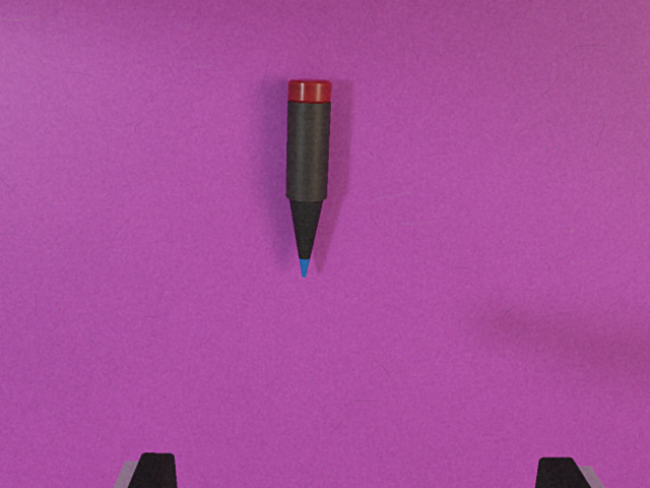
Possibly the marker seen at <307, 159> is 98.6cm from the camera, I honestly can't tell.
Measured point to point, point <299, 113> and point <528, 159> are 10.6cm apart.
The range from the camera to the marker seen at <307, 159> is 24.6cm.
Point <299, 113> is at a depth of 24.1cm.
